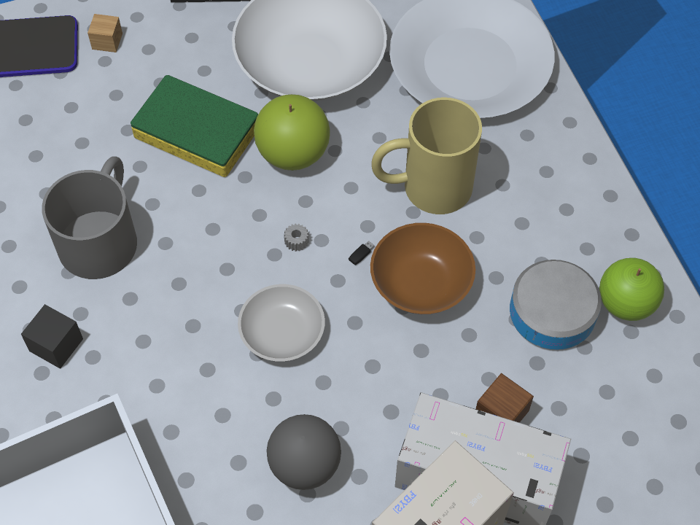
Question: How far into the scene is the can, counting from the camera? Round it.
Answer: 119 cm

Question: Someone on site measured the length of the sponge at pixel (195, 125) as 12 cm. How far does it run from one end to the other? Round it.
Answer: 12 cm

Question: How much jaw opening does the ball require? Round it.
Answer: 7 cm

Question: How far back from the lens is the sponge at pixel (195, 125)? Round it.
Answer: 132 cm

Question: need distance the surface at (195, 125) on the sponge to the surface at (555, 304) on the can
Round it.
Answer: 42 cm

